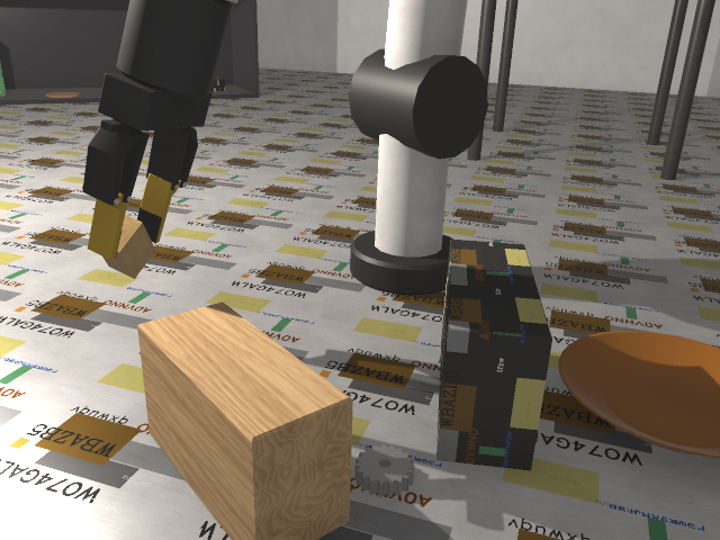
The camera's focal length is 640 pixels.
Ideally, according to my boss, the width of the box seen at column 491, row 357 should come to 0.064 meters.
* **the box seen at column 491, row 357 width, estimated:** 0.067 meters
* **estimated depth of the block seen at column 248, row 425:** 0.325 meters
